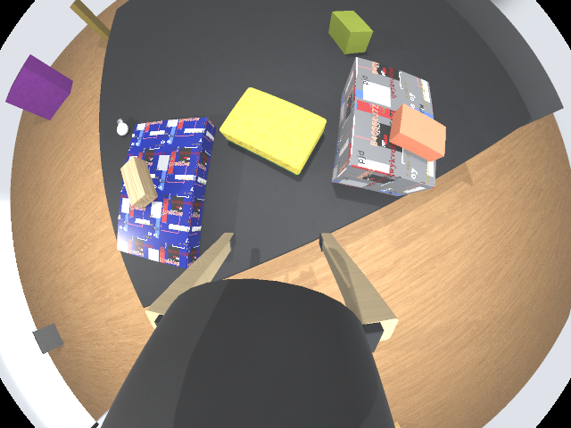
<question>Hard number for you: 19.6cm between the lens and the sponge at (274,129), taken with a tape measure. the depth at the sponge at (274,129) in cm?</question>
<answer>19.6cm</answer>
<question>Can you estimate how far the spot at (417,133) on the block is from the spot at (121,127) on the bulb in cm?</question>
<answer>Approx. 37.2cm</answer>
